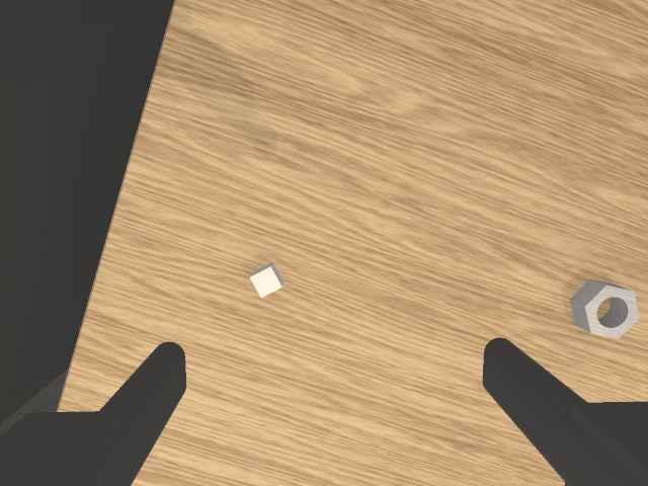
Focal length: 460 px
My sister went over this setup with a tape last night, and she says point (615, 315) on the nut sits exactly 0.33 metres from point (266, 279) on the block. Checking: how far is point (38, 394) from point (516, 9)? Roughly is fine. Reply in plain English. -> The straight-line distance between point (38, 394) and point (516, 9) is 1.46 metres.
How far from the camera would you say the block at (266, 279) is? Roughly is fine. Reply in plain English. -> Measured from the camera, the block at (266, 279) is 0.4 metres away.
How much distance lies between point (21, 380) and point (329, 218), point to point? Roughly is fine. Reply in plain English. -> The Euclidean distance from point (21, 380) to point (329, 218) measures 0.61 metres.
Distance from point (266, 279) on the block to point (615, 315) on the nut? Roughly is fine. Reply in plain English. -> Taking depth into account, point (615, 315) on the nut and point (266, 279) on the block are 0.33 metres apart.
